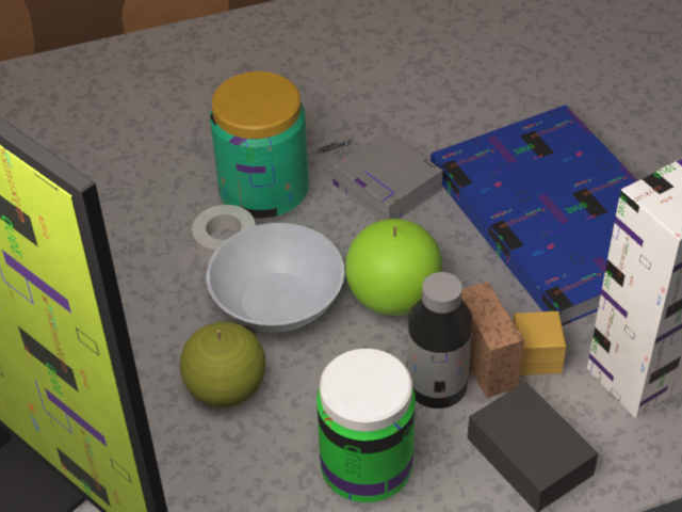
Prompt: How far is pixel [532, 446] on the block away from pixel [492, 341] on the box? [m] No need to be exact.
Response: About 0.09 meters apart.

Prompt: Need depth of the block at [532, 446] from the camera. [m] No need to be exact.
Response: It's roughly 0.99 meters from the lens.

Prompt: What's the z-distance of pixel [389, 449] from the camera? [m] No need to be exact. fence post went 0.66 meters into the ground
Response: The depth is 0.94 meters.

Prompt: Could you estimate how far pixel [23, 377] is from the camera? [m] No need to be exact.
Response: Its depth is about 0.79 meters.

